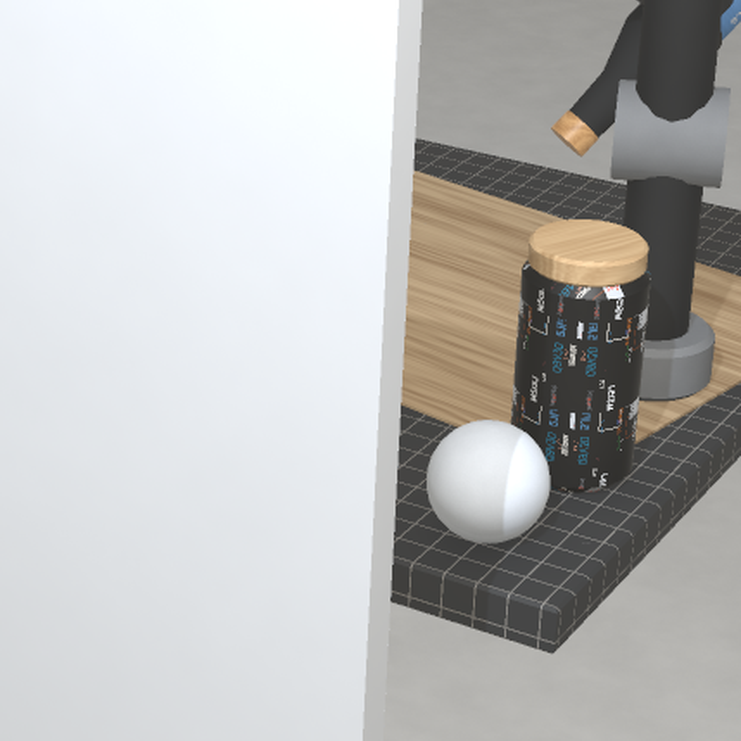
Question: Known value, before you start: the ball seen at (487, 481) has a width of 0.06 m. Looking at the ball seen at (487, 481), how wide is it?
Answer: 0.06 m

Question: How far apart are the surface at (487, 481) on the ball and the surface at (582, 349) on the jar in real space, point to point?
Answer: I get 0.09 m.

